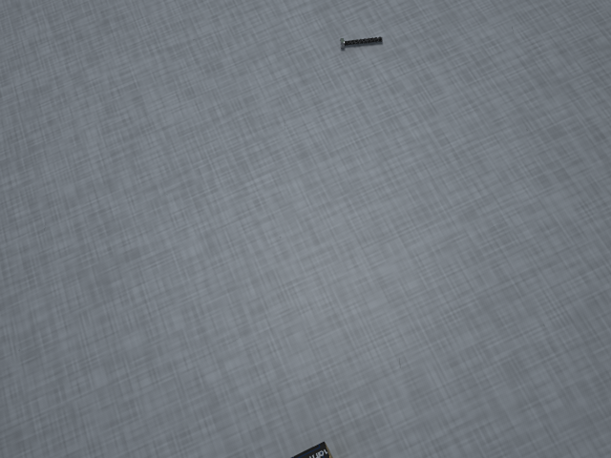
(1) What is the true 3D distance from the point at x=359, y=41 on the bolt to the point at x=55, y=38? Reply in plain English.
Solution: In the real scene, the point at x=359, y=41 on the bolt and the point at x=55, y=38 are separated by 284 mm, point to point.
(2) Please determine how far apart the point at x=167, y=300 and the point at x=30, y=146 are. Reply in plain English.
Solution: The 3D distance between the point at x=167, y=300 and the point at x=30, y=146 comes to 193 mm.
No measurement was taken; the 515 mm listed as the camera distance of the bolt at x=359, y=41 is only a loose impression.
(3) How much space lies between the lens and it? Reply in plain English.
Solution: The bolt at x=359, y=41 sits 471 mm from the camera.
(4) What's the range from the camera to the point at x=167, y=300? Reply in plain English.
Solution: The distance from the camera to the point at x=167, y=300 is 410 mm.
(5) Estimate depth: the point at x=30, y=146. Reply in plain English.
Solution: The camera is separated from the point at x=30, y=146 by 472 mm.
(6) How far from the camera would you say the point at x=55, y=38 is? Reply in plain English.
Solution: In camera coordinates, the point at x=55, y=38 has a depth of 514 mm.
